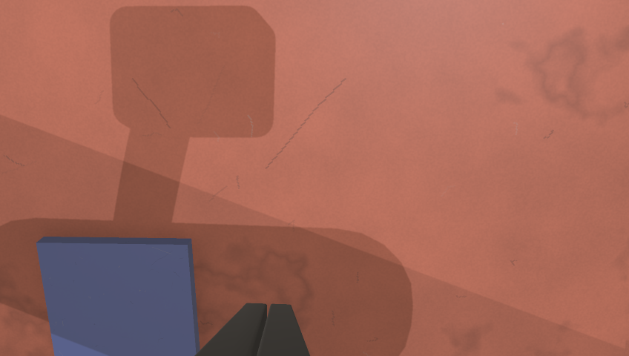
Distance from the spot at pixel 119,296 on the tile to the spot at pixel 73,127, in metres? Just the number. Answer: 0.062
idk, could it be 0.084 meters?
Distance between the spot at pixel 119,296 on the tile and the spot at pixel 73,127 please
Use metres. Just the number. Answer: 0.062
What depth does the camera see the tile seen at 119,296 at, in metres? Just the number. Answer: 0.207
